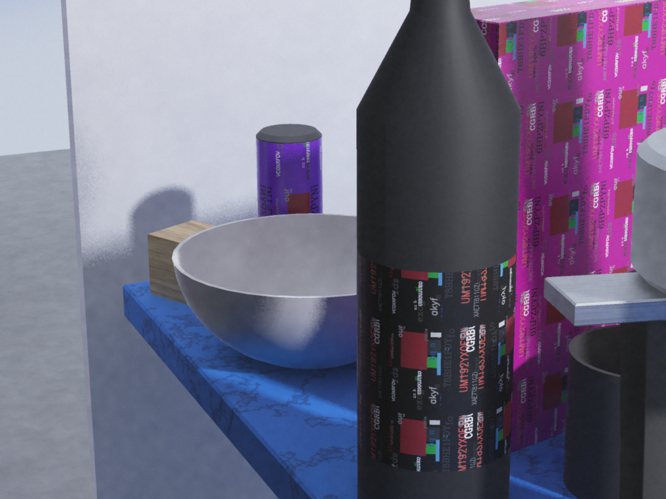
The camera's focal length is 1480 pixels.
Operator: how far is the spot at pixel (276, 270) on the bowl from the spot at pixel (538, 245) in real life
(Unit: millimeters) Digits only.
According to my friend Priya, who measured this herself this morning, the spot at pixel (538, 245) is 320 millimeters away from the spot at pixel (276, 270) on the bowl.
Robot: 320
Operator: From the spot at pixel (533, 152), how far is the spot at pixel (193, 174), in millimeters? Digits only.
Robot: 537
